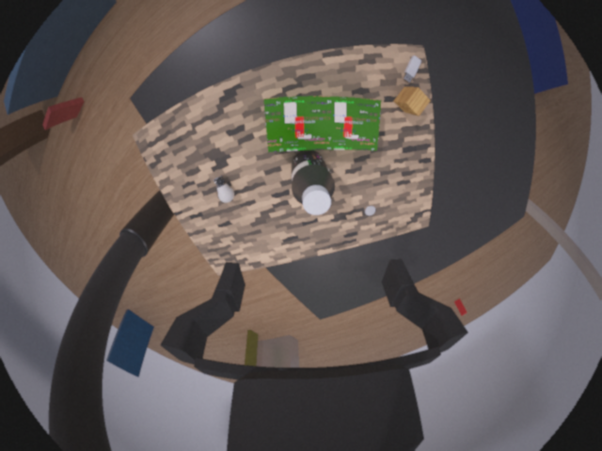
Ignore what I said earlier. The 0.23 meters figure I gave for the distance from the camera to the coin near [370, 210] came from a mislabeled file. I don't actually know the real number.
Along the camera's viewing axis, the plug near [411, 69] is 0.211 meters out.
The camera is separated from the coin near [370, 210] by 0.369 meters.
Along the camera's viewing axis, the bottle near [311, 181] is 0.223 meters out.
